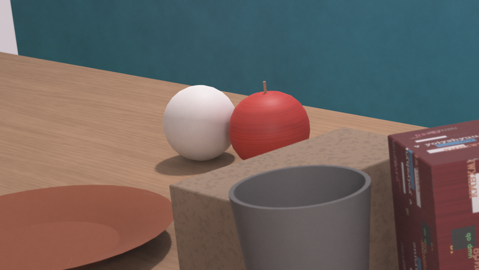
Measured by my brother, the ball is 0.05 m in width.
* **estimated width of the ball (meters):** 0.05
